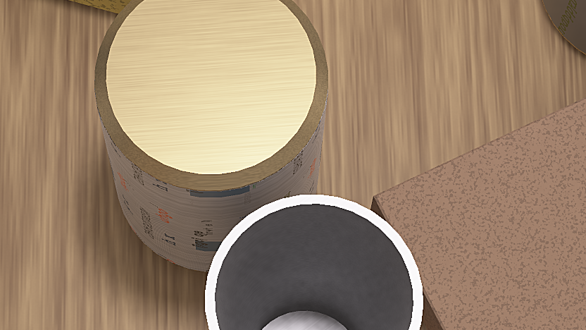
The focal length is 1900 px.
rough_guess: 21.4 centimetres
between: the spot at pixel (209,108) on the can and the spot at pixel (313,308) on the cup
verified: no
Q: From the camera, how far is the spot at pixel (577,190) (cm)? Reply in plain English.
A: The depth of the spot at pixel (577,190) is 67.2 centimetres.
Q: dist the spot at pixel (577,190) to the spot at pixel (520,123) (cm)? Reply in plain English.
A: The 3D distance between the spot at pixel (577,190) and the spot at pixel (520,123) comes to 4.7 centimetres.
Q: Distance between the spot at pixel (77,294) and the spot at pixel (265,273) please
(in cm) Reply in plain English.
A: Going straight from the spot at pixel (77,294) to the spot at pixel (265,273) covers 8.8 centimetres.
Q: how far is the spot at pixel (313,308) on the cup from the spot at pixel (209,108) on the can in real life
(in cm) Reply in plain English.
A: As the crow flies, the spot at pixel (209,108) on the can to the spot at pixel (313,308) on the cup is 11.6 centimetres.
